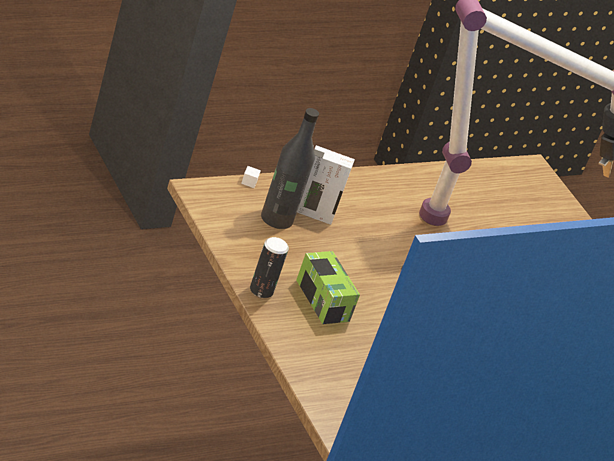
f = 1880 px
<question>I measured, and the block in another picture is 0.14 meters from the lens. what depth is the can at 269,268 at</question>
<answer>3.97 meters</answer>
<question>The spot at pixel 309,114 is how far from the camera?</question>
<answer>4.07 meters</answer>
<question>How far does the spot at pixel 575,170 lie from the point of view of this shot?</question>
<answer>6.41 meters</answer>
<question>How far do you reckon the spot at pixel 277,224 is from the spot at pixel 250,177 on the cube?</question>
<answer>0.15 meters</answer>
